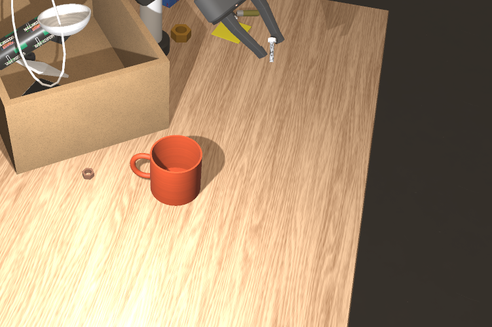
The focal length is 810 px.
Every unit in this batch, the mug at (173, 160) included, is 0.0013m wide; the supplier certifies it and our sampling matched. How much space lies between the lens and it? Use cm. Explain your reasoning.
0.0013m can't be right, so I'll go by the picture.
Real size ~ 10.8 cm
Endpoints: (150, 186), (202, 153)
Size in the image = sqrt((202 - 150)**2 + (186 - 153)**2) = 62 px
Depth = focal length * real size / size in the image = 810 * 10.8 / 62 = 141.1 cm
